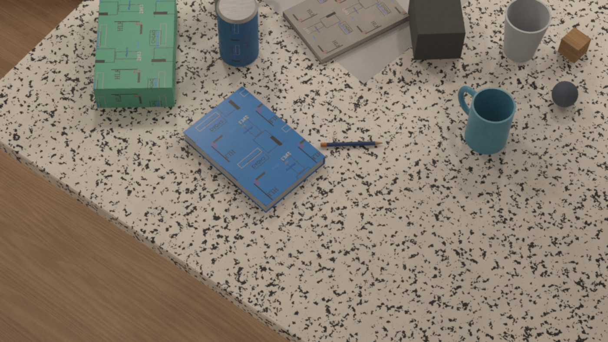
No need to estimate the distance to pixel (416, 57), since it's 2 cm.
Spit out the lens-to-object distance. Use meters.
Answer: That 2 cm doesn't fit this picture. I'd estimate 2.05 meters.
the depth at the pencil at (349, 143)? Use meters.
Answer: about 1.96 meters
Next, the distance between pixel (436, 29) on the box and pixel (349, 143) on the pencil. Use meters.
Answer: about 0.24 meters
